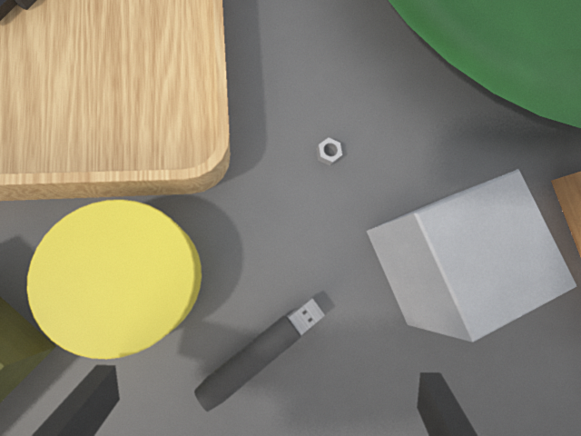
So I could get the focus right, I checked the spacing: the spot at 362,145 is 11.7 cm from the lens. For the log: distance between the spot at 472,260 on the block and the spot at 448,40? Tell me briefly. 7.5 cm
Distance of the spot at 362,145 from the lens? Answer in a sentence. It's 11.7 cm away.
